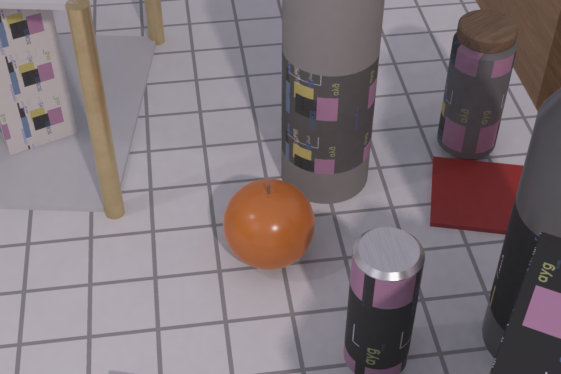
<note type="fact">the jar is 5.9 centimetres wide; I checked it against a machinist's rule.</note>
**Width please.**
The jar measures 5.9 centimetres across.

